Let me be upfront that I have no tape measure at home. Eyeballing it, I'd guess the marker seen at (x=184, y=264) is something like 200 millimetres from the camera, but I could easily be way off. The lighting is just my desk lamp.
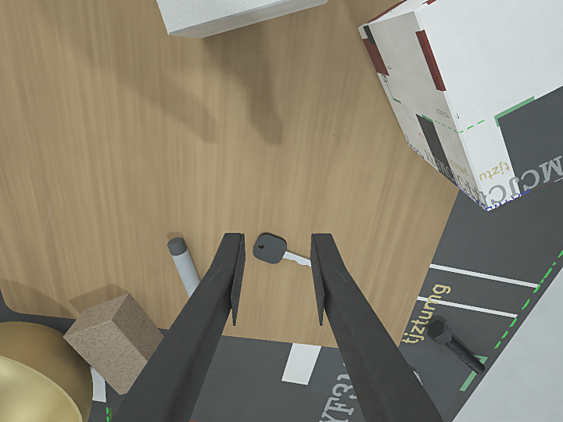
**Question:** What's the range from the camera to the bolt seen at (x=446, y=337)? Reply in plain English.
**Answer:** In camera coordinates, the bolt seen at (x=446, y=337) has a depth of 264 millimetres.

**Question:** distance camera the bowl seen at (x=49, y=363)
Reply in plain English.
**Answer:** Relative to the camera, the bowl seen at (x=49, y=363) sits at a depth of 243 millimetres.

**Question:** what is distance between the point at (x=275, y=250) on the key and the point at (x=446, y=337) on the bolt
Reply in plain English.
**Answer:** Going straight from the point at (x=275, y=250) on the key to the point at (x=446, y=337) on the bolt covers 155 millimetres.

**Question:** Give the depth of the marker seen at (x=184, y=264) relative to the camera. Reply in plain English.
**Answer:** Relative to the camera, the marker seen at (x=184, y=264) sits at a depth of 245 millimetres.

